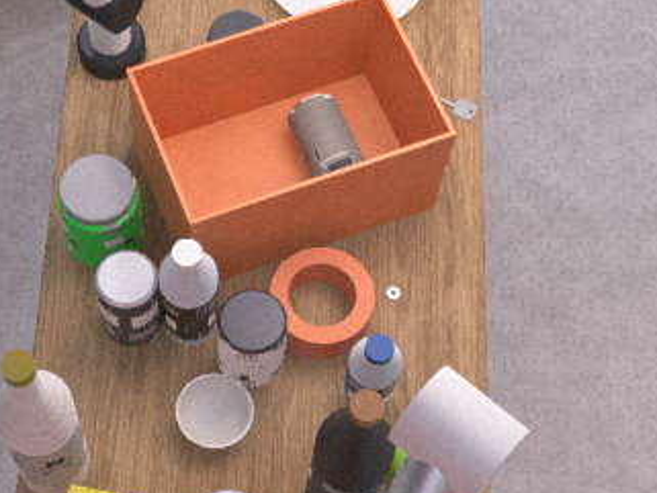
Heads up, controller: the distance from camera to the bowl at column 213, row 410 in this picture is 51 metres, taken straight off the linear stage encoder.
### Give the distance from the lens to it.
It looks closer to 1.51 metres, so I'd double-check that 51 metres.

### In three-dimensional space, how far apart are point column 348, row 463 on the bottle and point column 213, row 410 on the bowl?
roughly 0.27 metres

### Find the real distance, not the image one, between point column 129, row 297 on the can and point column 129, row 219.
roughly 0.11 metres

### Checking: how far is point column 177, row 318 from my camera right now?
roughly 1.47 metres

